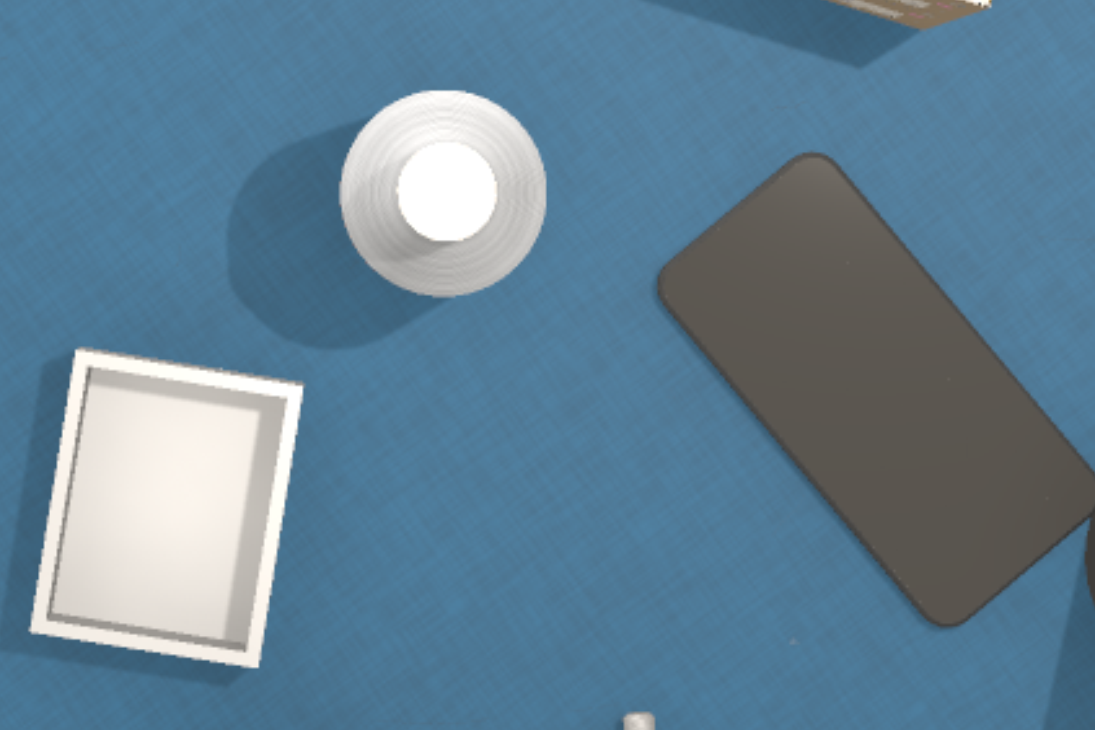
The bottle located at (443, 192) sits 115 centimeters from the camera.
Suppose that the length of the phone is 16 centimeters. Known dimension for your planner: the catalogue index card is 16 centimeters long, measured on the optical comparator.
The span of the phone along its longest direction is 16 centimeters.
